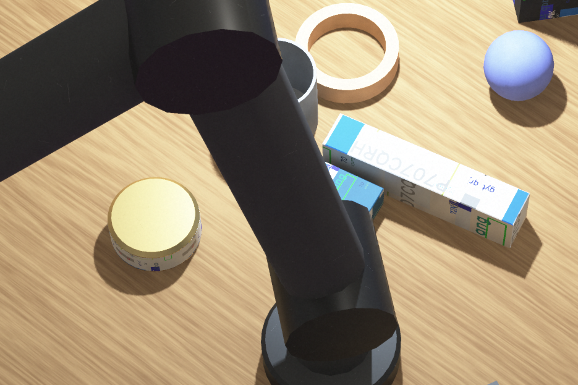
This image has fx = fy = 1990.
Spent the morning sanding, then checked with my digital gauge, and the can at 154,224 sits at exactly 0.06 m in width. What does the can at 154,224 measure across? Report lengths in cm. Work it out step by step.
Real size ≈ 6.0 cm, as given
No estimate is needed, so the answer is 6.0 cm.
